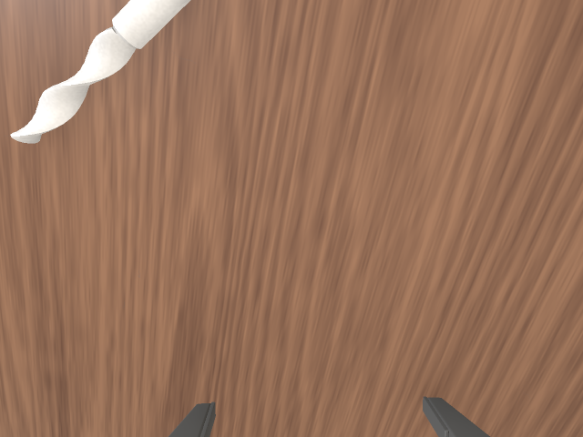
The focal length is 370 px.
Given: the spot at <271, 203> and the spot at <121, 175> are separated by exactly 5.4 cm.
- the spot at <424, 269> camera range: 13 cm
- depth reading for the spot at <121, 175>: 13.1 cm
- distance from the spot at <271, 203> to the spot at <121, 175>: 5.4 cm
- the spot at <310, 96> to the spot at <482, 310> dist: 9.6 cm
